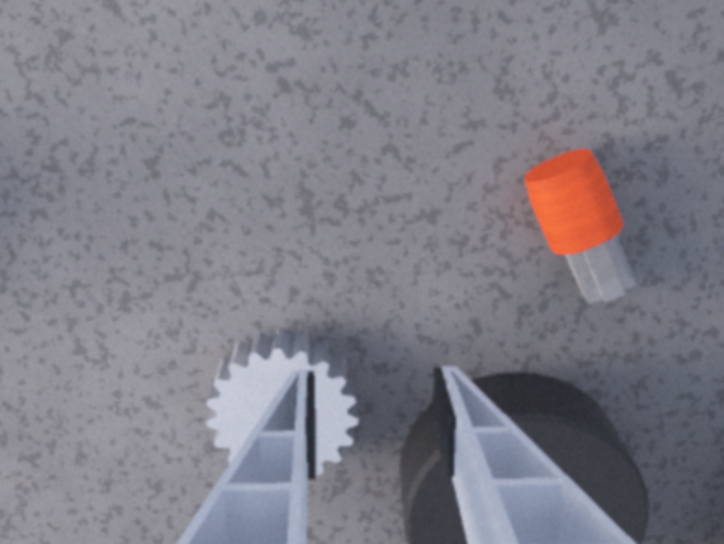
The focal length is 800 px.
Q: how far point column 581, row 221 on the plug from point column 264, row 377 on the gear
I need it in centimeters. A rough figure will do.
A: 8
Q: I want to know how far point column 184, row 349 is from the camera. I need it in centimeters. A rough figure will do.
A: 21
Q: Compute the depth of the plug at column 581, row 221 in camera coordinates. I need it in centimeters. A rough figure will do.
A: 18
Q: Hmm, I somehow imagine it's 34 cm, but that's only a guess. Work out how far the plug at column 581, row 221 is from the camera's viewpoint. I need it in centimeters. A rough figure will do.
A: 18
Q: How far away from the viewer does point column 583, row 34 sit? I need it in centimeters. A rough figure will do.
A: 18
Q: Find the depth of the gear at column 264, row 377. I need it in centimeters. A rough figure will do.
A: 20
